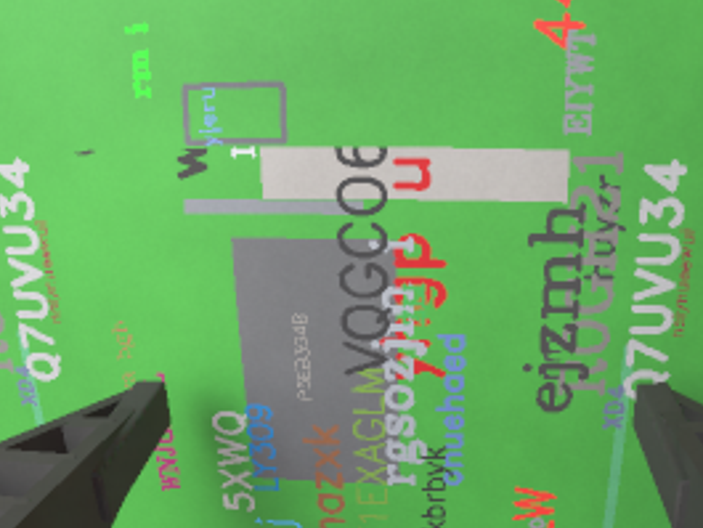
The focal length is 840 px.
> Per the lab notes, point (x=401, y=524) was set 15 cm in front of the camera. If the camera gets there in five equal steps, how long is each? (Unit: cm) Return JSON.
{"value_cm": 3}
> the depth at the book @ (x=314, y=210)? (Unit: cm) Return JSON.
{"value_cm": 13.2}
